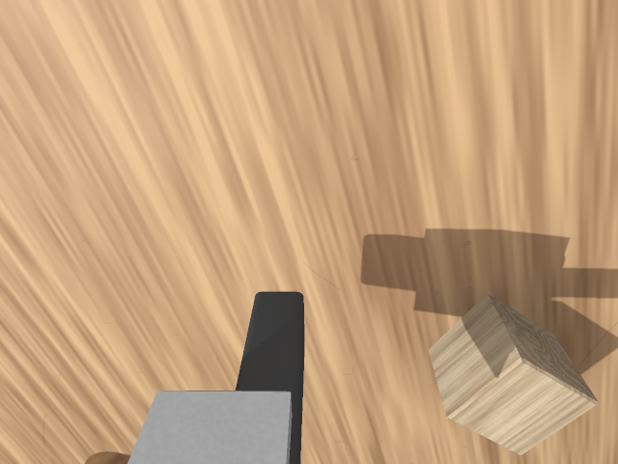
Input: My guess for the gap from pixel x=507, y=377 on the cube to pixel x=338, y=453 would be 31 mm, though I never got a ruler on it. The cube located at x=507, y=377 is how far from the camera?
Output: 116 mm
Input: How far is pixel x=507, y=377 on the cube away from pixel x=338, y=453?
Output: 98 mm
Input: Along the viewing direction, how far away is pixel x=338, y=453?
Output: 183 mm
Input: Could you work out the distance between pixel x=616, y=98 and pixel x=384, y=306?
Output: 88 mm
